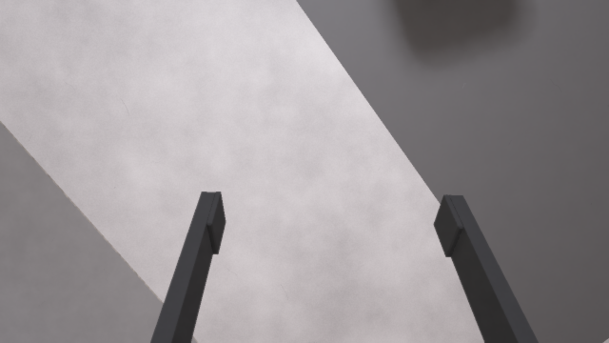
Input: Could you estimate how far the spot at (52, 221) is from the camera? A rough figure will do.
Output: About 36 inches
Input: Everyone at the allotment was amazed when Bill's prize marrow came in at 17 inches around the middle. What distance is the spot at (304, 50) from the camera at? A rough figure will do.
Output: About 10 inches
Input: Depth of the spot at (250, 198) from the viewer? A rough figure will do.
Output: About 10 inches
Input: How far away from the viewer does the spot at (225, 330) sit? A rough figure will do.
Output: About 10 inches
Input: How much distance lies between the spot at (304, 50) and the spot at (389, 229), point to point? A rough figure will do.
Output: About 6 inches
